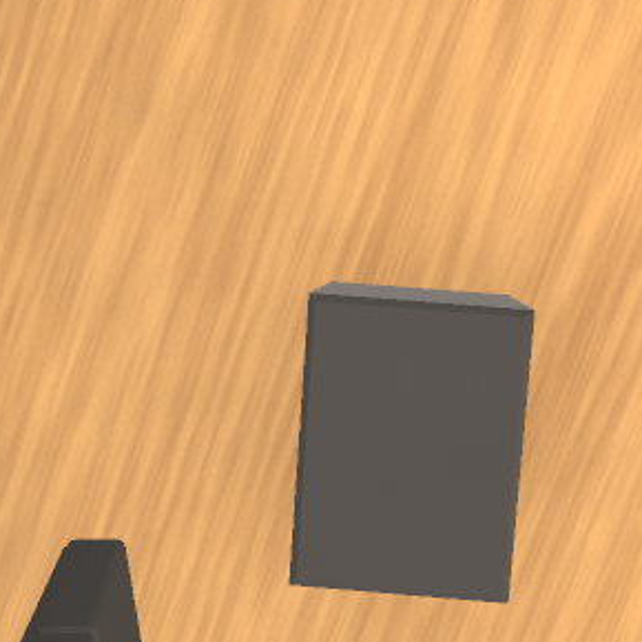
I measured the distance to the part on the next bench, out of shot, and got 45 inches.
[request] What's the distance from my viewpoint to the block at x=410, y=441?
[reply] It's about 6.4 inches away.
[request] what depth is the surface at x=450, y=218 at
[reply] Estimated at 8.2 inches.
